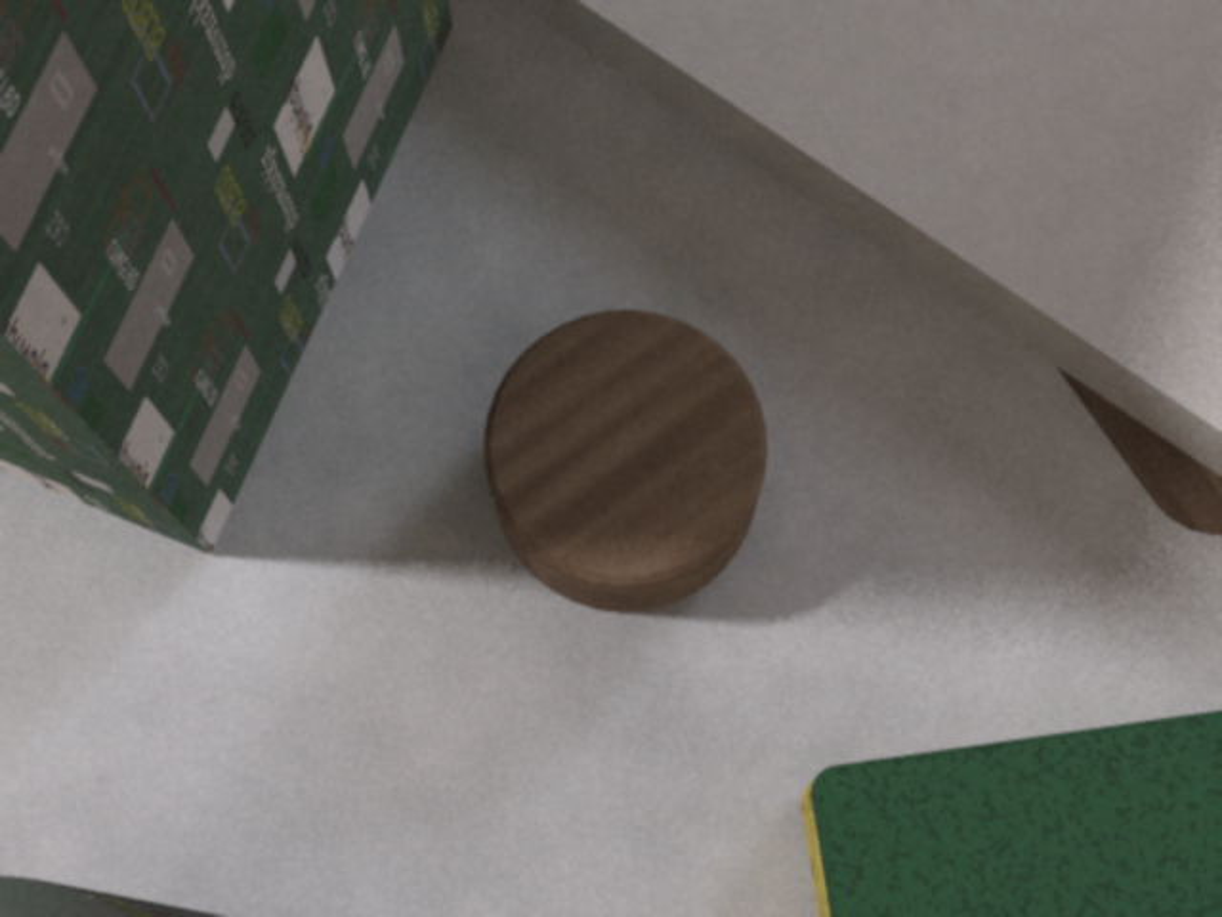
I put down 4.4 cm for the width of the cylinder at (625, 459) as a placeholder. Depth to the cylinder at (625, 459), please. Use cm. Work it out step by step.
True size: about 3.9 cm
Edge pixels: (492, 490), (764, 430)
Size in the image = sqrt((764 - 492)^2 + (490 - 430)^2) = 279 px
Focal length: about 2230 px
Distance from the camera = focal length * true size / size in the image = 2230 * 3.9 / 279 = 31.2 cm
